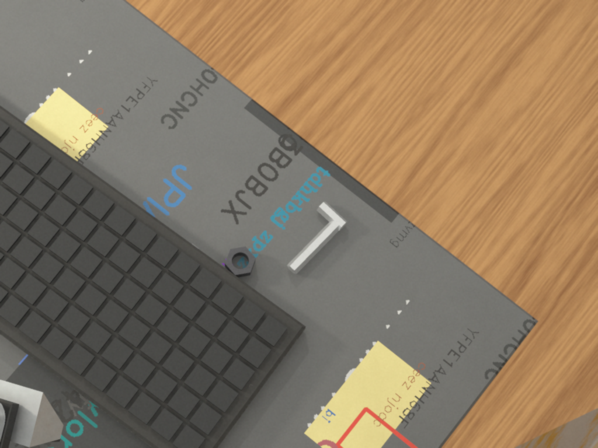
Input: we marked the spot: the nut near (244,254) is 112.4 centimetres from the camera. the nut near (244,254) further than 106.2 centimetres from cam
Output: Yes.
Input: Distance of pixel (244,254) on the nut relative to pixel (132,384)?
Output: It comes to 14.1 centimetres.
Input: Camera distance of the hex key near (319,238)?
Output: It's 113.2 centimetres away.
